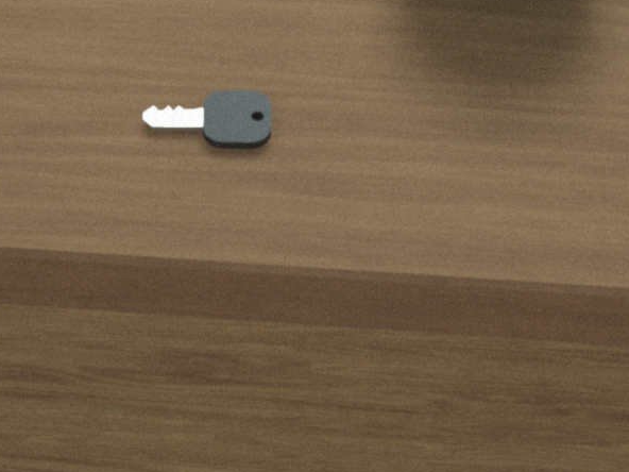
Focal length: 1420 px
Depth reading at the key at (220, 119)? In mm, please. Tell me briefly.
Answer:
443 millimeters, roughly.
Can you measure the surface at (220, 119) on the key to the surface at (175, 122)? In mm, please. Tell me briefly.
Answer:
About 14 millimeters apart.
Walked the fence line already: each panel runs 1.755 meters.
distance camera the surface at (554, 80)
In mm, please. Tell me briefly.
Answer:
About 464 millimeters.
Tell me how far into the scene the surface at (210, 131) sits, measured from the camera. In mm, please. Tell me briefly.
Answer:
Somewhere near 440 millimeters.
